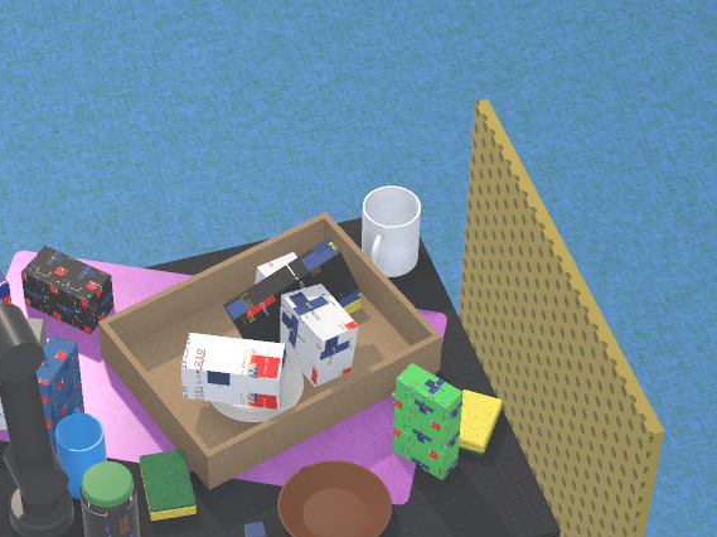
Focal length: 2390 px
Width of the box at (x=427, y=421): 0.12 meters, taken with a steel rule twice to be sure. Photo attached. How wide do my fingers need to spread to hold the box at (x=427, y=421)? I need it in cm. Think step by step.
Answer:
Actual size ≈ 12.0 cm (from the question)
So the width is 12.0 cm.
